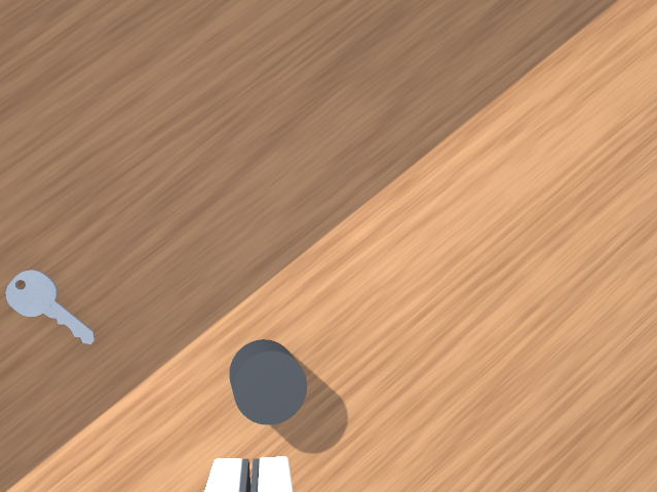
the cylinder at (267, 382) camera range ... 8.6 inches
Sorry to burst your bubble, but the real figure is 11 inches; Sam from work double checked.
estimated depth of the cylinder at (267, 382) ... 11 inches
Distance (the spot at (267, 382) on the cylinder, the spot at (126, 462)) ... 3.7 inches
